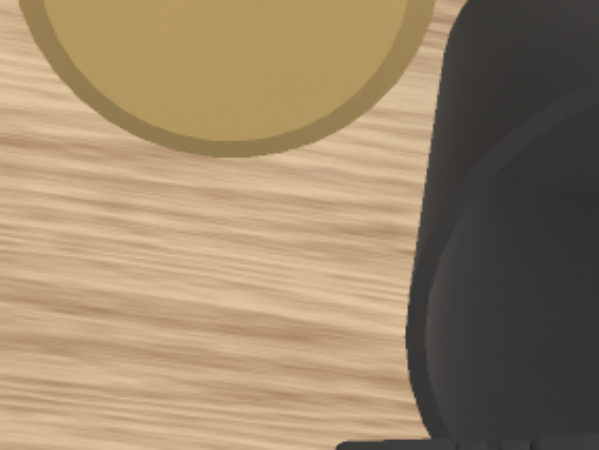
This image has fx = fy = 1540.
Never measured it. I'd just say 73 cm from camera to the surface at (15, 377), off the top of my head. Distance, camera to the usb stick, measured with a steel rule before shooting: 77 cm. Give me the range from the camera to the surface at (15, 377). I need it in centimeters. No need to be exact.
37 cm
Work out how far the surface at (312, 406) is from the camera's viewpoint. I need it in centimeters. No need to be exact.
37 cm
